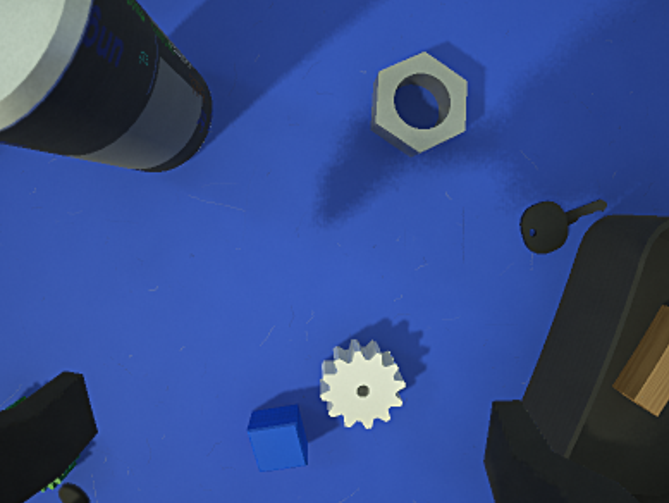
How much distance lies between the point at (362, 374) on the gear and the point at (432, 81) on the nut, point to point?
13.1 centimetres
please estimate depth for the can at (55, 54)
8 centimetres
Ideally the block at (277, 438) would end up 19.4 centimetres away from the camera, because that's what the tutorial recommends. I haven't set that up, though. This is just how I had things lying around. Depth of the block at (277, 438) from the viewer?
20.2 centimetres
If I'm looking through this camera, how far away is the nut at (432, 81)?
19.9 centimetres
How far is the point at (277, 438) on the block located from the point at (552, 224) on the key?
16.3 centimetres
